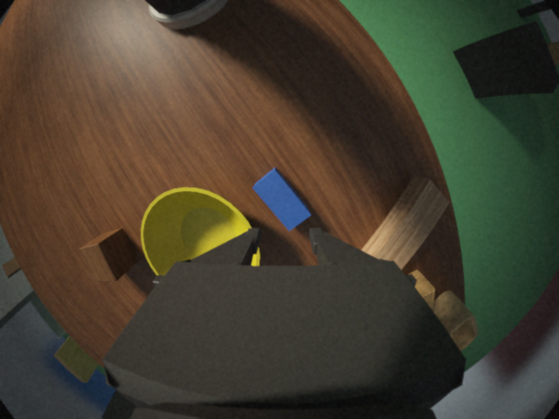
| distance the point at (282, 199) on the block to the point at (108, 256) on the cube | 19.9 cm |
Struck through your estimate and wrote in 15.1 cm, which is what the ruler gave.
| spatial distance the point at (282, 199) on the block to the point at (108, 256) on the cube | 15.1 cm |
